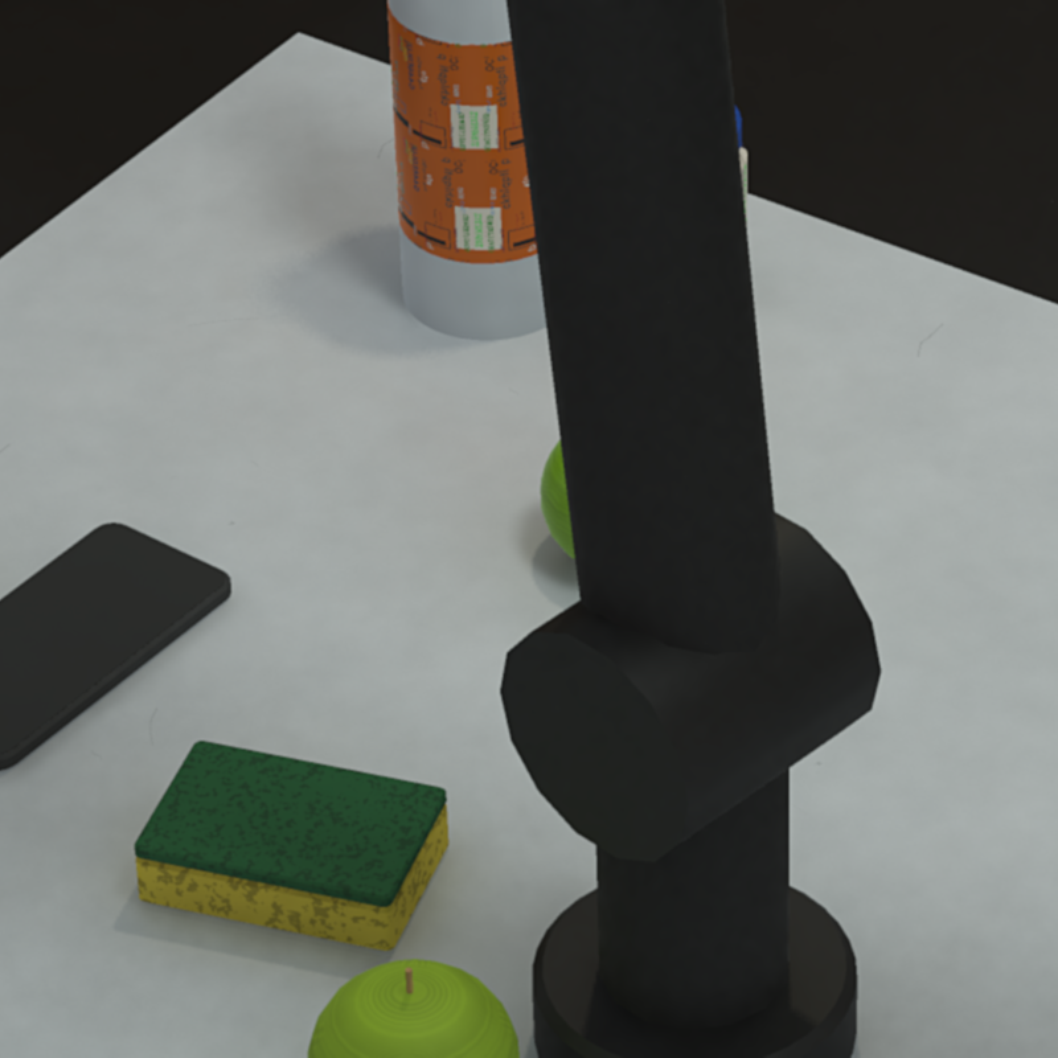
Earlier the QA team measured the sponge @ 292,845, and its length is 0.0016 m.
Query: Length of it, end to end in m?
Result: It looks closer to 0.11 m, so I'd double-check that 0.0016 m.
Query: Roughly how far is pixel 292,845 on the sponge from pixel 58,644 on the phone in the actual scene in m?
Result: 0.18 m
